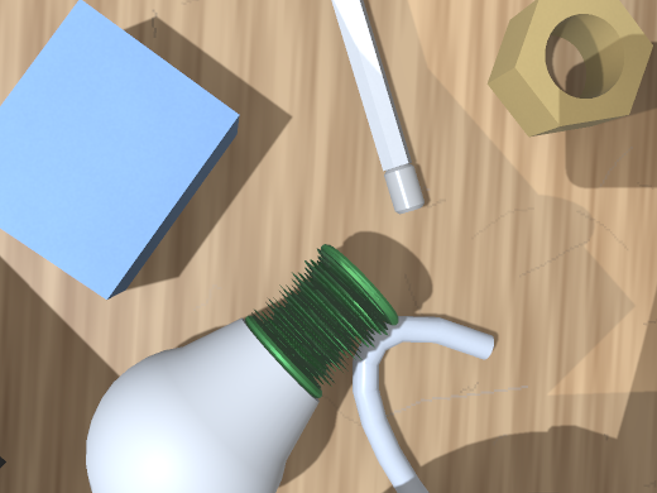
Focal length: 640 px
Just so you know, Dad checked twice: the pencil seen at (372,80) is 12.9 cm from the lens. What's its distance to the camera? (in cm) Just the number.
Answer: 12.9
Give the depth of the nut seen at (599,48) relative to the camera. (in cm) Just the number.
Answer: 13.6
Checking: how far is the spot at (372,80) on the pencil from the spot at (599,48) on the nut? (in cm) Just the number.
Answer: 4.9
